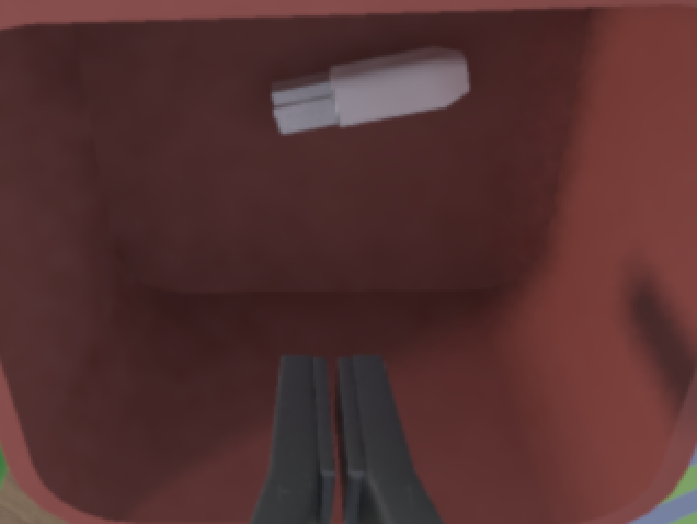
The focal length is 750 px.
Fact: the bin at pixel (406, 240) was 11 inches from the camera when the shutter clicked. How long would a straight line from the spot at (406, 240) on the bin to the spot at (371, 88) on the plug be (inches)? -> 2.8 inches
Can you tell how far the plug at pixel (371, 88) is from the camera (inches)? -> That's 8.8 inches.
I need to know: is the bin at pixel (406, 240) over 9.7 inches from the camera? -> yes
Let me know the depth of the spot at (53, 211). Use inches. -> 8.1 inches from the camera.
